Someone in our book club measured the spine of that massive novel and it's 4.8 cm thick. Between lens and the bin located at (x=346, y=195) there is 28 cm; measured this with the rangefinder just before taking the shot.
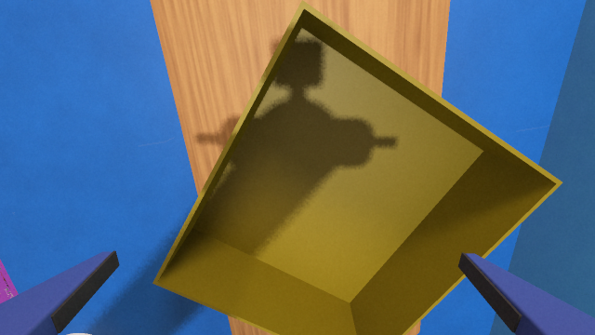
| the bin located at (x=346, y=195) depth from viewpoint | 28 cm |
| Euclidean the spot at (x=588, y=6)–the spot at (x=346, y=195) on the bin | 63.3 cm |
